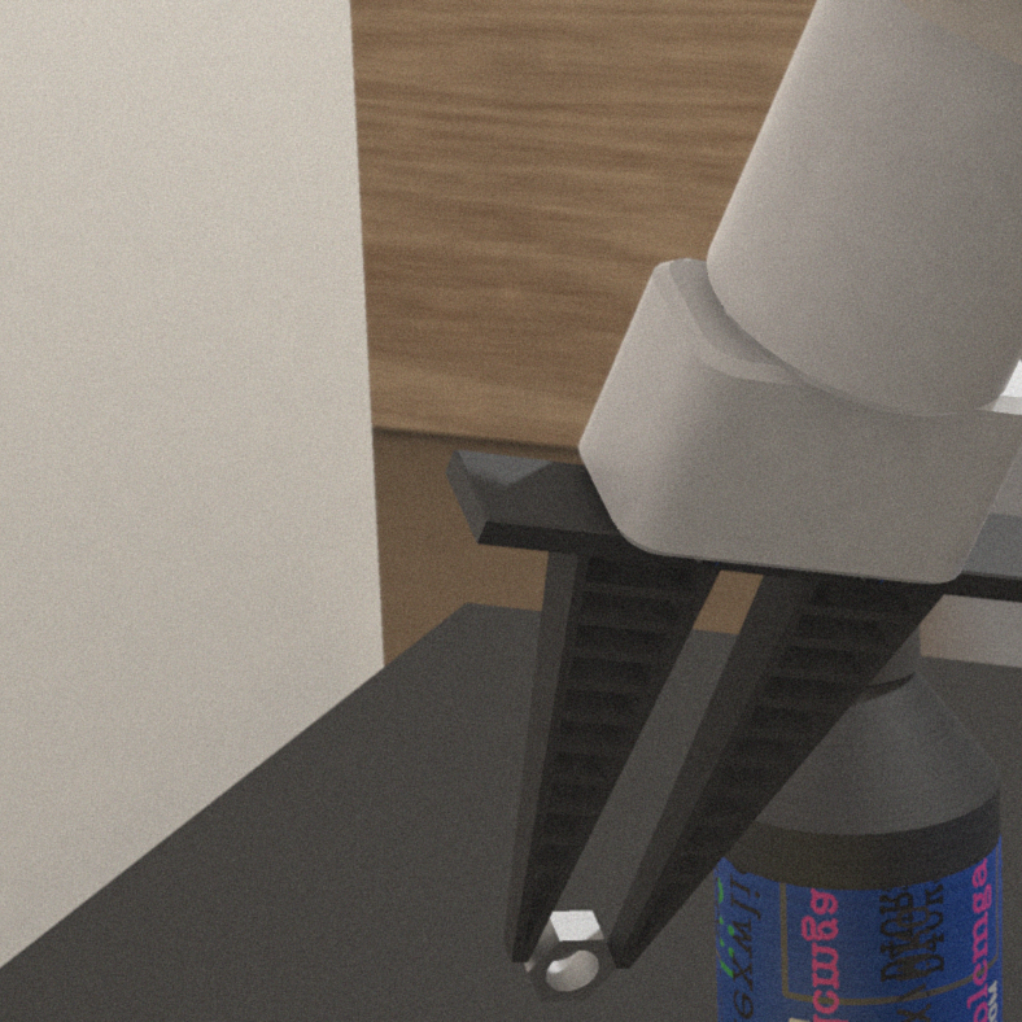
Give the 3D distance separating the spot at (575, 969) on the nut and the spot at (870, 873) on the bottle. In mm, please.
137 millimeters
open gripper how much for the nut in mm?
16 millimeters
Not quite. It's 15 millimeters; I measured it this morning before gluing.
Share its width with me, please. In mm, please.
15 millimeters
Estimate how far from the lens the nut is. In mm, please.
856 millimeters
